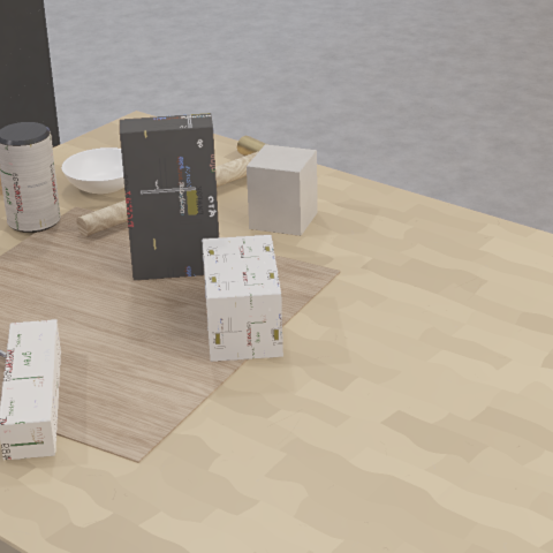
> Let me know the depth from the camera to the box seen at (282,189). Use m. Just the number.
1.57
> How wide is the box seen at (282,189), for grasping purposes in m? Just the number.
0.08
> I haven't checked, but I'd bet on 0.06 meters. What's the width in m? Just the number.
0.08
